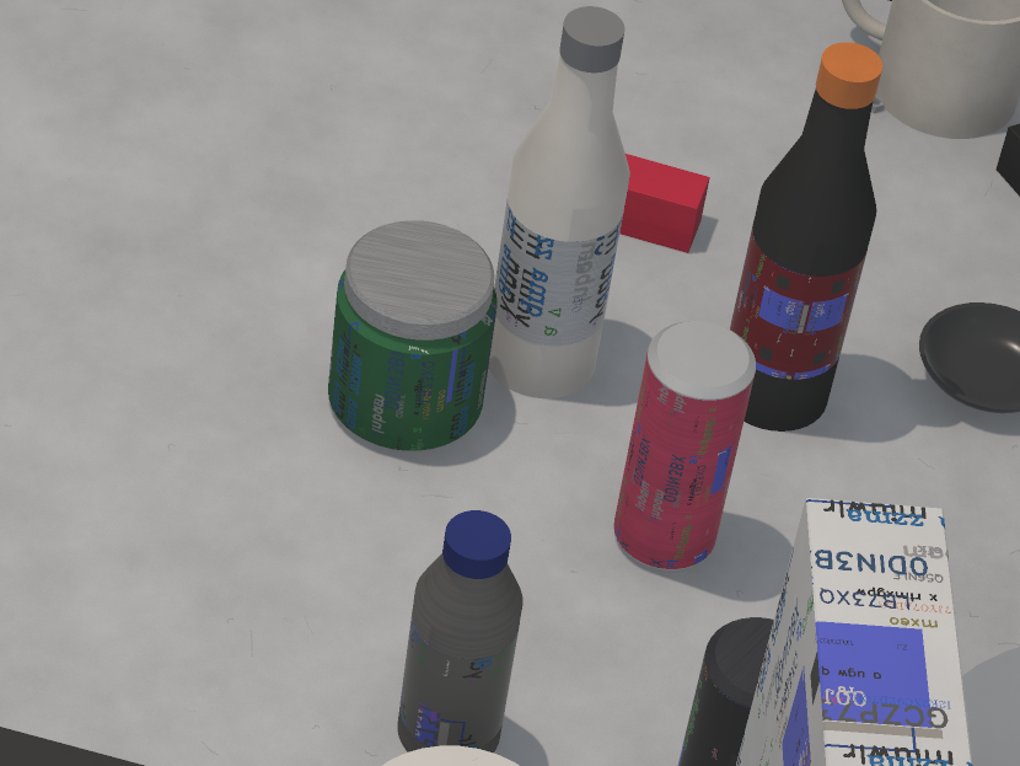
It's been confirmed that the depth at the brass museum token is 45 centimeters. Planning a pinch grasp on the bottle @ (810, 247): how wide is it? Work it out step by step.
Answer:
Distance ≈ 160.2 cm
Opposite edges: (754, 222), (867, 250)
Span in the image = sqrt((867 - 754)^2 + (250 - 222)^2) = 116 px
Focal length ≈ 3160 px
Physical span = distance * span in the image / focal length = 160.2 * 116 / 3160 = 5.9 cm
